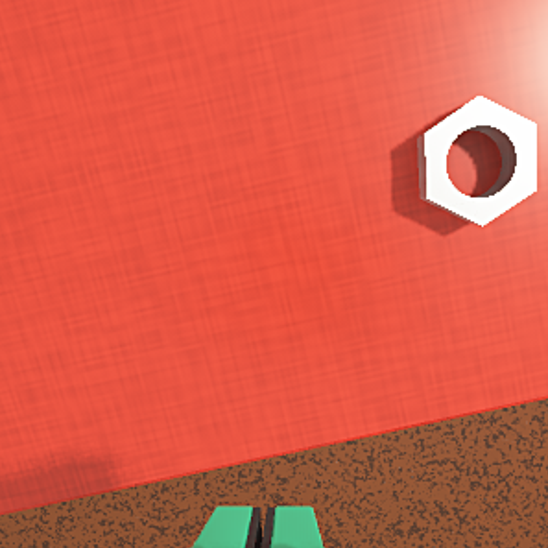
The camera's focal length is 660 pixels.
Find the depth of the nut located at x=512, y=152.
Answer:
~23.5 cm
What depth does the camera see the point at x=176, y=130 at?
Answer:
~25.9 cm
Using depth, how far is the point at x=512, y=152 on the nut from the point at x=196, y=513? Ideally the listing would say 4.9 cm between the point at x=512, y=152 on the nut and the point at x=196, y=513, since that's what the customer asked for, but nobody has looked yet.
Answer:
~99.6 cm
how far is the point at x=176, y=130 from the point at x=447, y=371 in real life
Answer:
~14.2 cm
